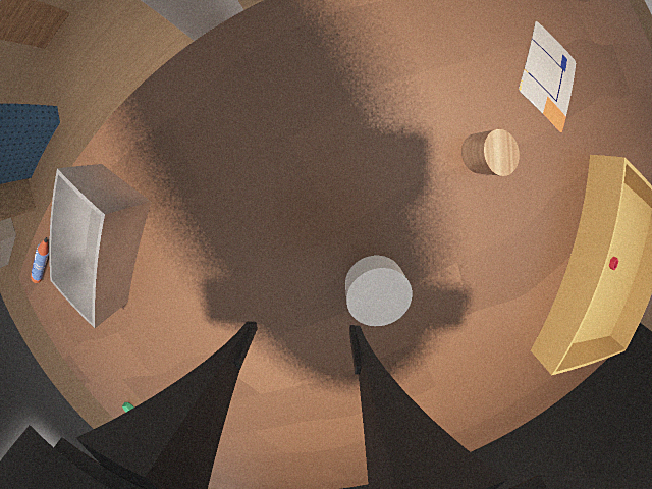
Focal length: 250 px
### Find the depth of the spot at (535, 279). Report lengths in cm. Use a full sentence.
The spot at (535, 279) is at a depth of 16 cm.

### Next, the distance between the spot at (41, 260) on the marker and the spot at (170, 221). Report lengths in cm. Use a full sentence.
From the spot at (41, 260) on the marker to the spot at (170, 221) it is 22 cm.

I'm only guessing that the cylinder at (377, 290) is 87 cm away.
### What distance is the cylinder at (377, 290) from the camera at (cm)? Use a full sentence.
The cylinder at (377, 290) sits 14.1 cm from the camera.

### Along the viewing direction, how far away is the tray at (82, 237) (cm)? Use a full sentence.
The tray at (82, 237) has a depth from the camera of 15.1 cm.

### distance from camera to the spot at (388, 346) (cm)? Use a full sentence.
The spot at (388, 346) has a depth from the camera of 17.8 cm.

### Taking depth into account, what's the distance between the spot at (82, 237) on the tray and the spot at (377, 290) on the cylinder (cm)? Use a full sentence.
Going straight from the spot at (82, 237) on the tray to the spot at (377, 290) on the cylinder covers 24.8 cm.

